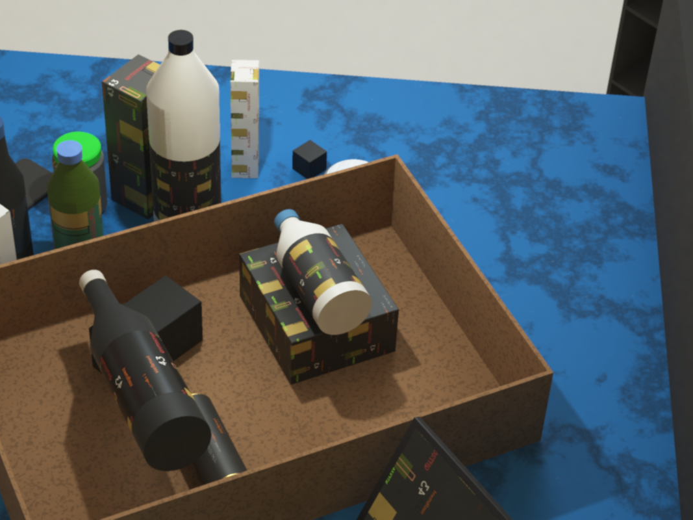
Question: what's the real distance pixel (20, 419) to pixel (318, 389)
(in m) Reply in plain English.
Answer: From pixel (20, 419) to pixel (318, 389) it is 0.35 m.

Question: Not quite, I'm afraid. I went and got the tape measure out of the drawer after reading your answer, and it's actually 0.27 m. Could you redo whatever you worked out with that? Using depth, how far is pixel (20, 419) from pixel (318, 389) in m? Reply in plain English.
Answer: Between pixel (20, 419) and pixel (318, 389), the distance is 0.27 m.

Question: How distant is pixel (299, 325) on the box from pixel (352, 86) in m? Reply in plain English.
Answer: The distance from pixel (299, 325) on the box to pixel (352, 86) is 0.43 m.

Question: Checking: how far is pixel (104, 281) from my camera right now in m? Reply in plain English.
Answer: The depth of pixel (104, 281) is 1.52 m.

